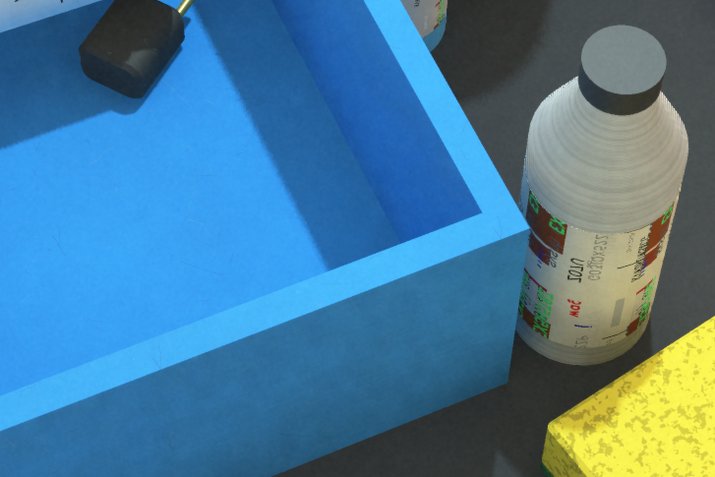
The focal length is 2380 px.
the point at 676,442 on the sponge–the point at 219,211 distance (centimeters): 22.1
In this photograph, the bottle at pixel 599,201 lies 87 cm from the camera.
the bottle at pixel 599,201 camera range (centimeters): 87
